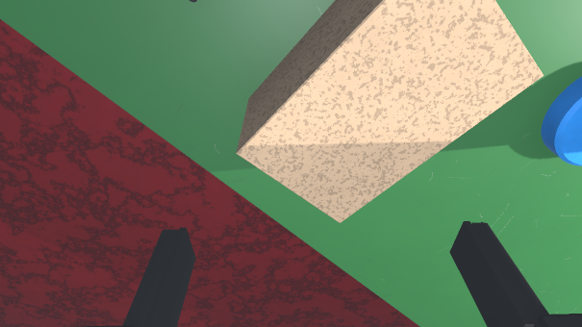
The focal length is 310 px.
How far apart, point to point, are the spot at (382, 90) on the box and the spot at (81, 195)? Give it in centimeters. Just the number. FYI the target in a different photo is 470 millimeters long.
125.5
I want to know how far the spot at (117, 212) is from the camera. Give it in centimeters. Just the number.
117.6
